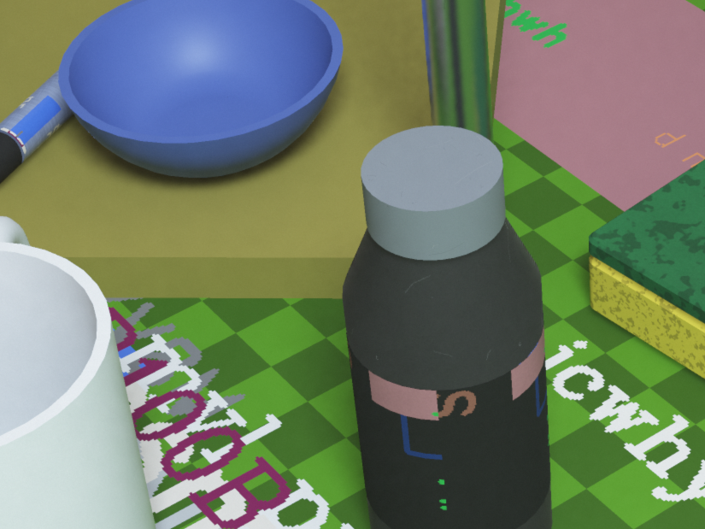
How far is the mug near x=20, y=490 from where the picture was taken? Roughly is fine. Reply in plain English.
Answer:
The mug near x=20, y=490 has a depth from the camera of 0.45 m.
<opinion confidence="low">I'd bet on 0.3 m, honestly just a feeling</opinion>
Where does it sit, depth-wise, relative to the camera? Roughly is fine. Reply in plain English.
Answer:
The mug near x=20, y=490 is at a depth of 0.45 m.
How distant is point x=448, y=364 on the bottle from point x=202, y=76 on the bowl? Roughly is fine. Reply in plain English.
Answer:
The vector from point x=202, y=76 on the bowl to point x=448, y=364 on the bottle has a length of 0.21 m.
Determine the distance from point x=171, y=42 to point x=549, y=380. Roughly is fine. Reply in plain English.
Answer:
The 3D distance between point x=171, y=42 and point x=549, y=380 comes to 0.17 m.
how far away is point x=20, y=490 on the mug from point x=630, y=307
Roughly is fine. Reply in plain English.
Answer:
The 3D distance between point x=20, y=490 on the mug and point x=630, y=307 comes to 0.18 m.
